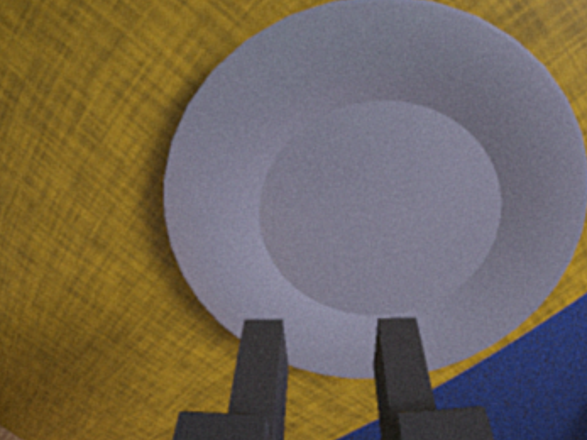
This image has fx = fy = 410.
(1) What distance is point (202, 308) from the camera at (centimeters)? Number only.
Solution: 27.6
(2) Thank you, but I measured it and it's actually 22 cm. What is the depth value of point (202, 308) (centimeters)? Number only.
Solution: 22
